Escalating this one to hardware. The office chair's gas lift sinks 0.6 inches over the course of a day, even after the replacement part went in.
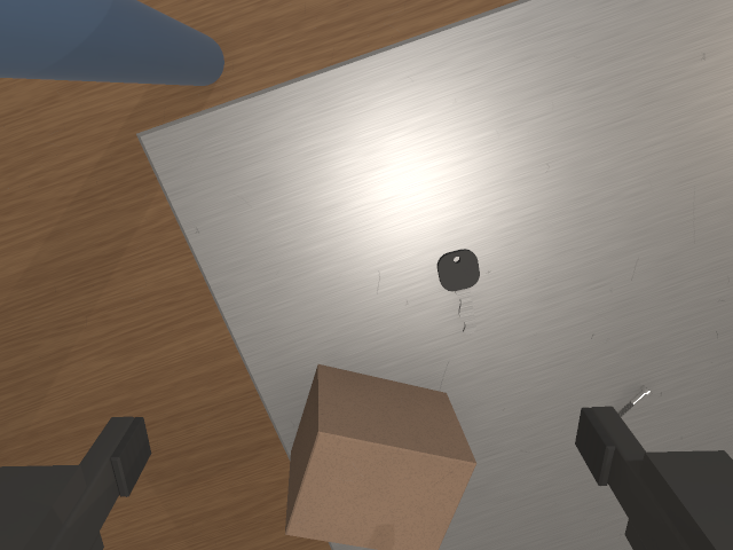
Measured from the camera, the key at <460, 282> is 11.6 inches away.
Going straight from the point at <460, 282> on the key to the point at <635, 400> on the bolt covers 5.7 inches.
